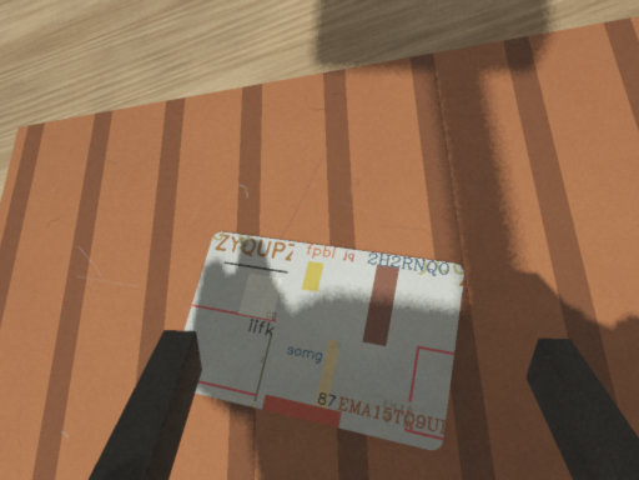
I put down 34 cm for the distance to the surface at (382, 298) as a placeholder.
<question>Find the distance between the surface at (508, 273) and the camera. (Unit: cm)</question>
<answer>Around 14.6 centimeters.</answer>
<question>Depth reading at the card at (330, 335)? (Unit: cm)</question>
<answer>Roughly 15 centimeters from the viewpoint.</answer>
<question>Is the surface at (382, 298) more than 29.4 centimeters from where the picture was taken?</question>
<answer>Nope.</answer>
